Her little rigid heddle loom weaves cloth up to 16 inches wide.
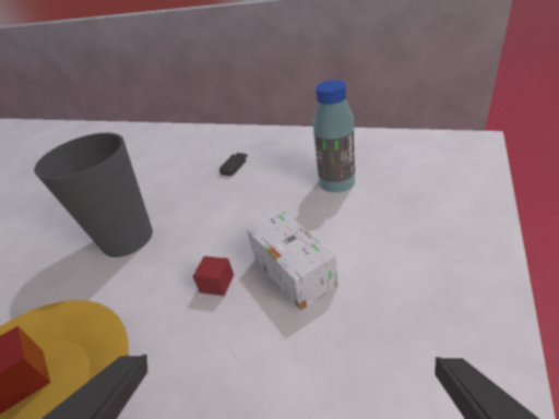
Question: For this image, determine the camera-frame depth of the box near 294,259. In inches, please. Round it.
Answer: 12 inches

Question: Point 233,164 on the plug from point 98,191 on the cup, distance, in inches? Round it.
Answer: 8 inches

